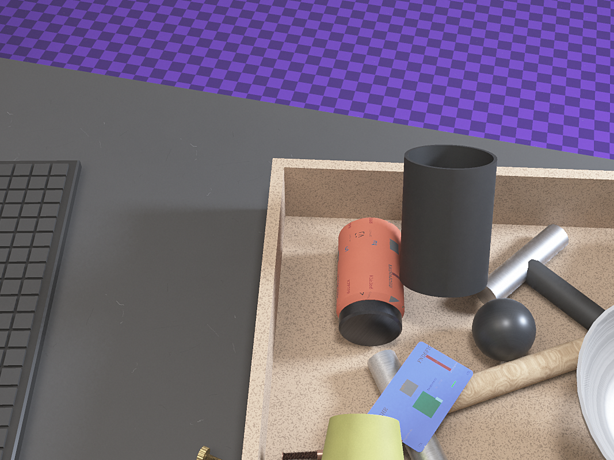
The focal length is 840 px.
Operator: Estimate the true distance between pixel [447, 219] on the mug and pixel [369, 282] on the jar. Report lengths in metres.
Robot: My estimate is 0.094 metres.
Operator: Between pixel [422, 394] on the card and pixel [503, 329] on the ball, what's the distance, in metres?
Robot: approx 0.089 metres
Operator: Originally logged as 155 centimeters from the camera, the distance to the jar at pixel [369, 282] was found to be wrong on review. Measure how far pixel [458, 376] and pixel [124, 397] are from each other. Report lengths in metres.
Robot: 0.289 metres
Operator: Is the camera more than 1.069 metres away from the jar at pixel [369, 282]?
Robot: No
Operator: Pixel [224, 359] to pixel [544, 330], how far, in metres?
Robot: 0.296 metres
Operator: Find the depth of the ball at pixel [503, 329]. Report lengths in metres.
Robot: Close to 0.712 metres.
